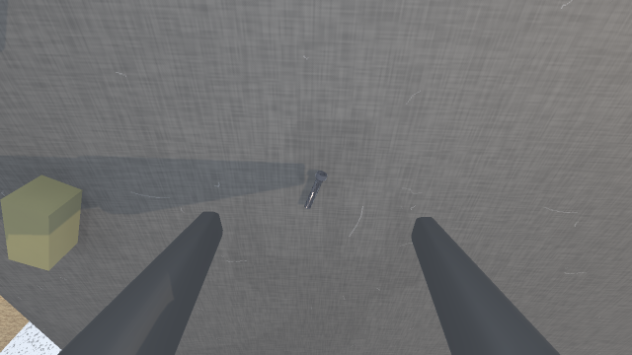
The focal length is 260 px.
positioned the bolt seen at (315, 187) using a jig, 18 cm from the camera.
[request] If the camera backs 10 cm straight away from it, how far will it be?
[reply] 28 cm
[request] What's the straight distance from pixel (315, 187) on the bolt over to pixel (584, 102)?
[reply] approximately 16.8 cm
